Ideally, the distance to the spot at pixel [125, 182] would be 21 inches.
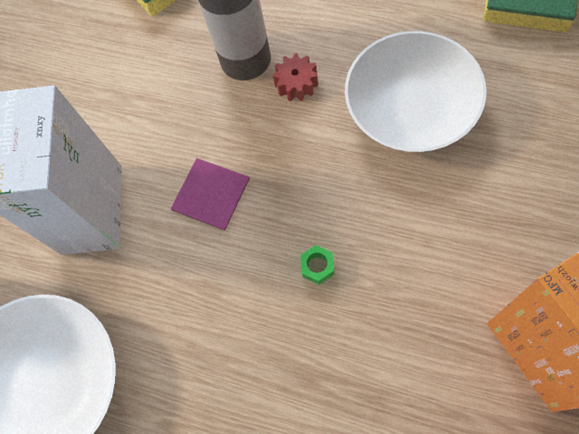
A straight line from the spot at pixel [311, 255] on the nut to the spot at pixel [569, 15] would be 15 inches long.
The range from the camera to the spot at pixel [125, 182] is 26.4 inches.
